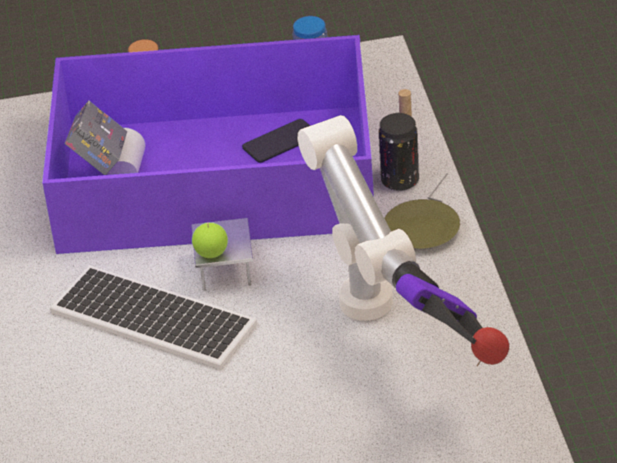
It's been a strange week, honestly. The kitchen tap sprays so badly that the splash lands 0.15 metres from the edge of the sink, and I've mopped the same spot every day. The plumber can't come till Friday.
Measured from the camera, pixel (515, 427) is 3.3 metres away.
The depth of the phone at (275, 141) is 3.9 metres.
